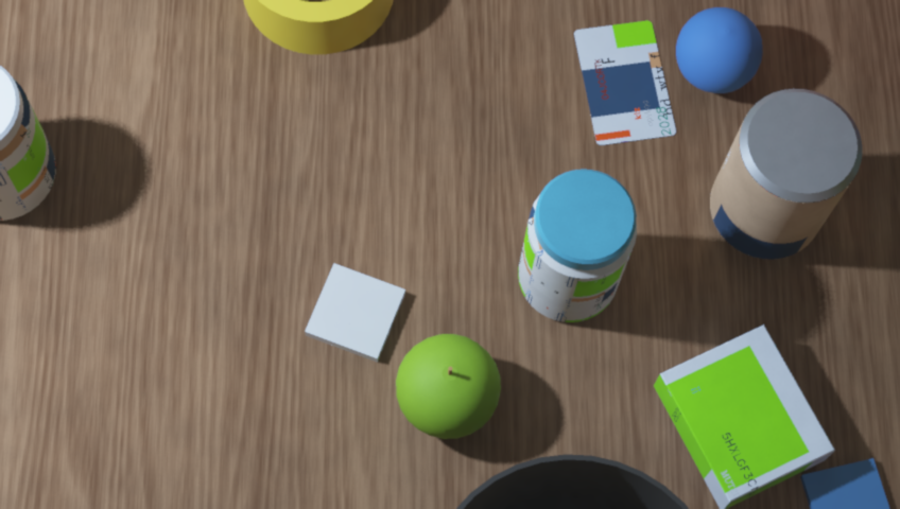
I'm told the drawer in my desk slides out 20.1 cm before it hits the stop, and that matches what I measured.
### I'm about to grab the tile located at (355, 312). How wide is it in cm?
4.9 cm.

